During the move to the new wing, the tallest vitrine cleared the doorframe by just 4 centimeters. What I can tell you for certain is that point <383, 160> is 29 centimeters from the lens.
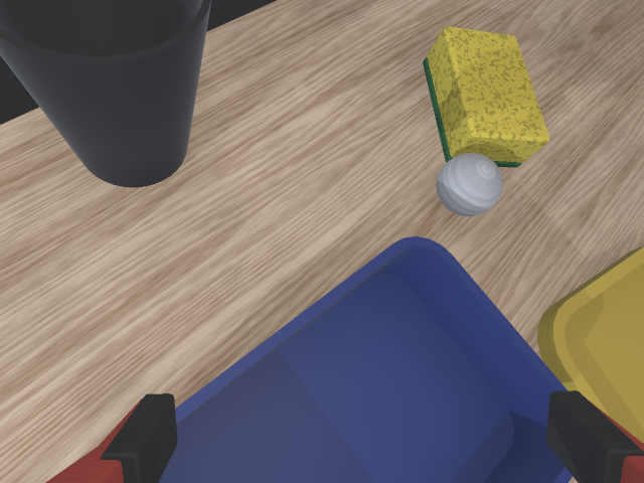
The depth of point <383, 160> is 29 centimeters.
